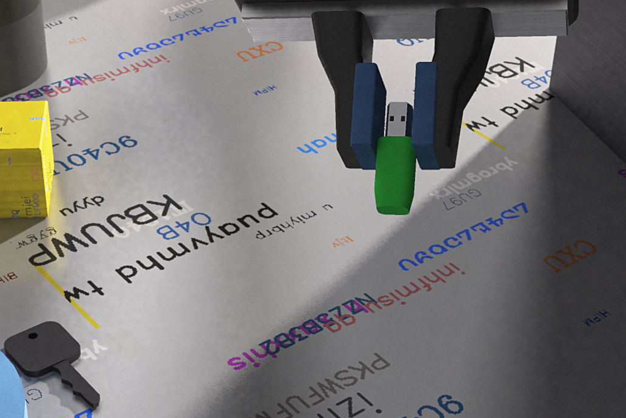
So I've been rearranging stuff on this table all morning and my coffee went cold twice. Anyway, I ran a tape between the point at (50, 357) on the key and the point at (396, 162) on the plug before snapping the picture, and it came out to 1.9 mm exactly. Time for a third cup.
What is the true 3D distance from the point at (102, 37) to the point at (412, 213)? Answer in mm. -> 238 mm
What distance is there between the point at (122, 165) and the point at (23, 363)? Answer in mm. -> 153 mm
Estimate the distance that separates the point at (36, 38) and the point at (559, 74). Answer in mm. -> 282 mm
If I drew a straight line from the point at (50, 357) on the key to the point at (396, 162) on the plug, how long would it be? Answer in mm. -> That 1.9 mm doesn't fit this picture. I'd estimate 196 mm.
